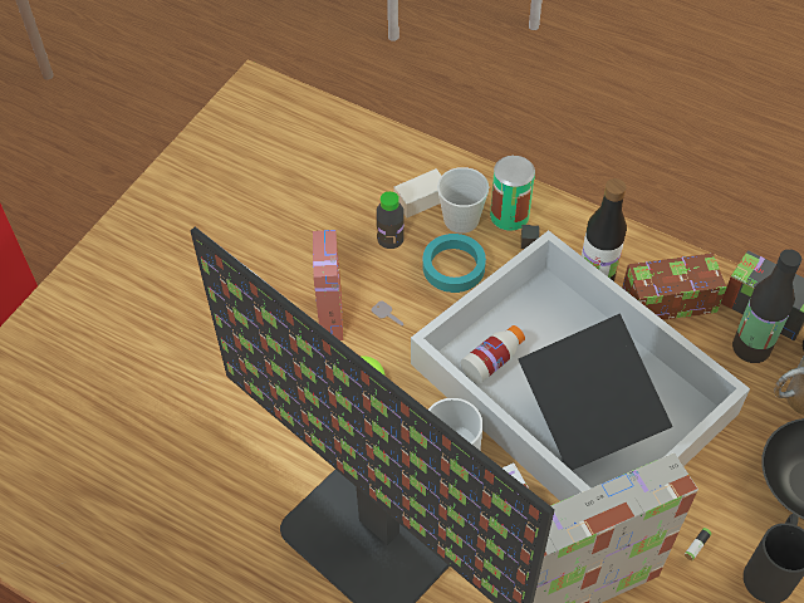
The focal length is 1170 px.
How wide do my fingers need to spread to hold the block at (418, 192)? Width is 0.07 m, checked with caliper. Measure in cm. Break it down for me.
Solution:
True size ≈ 7.0 cm (from the question)
No estimate is needed, so the answer is 7.0 cm.
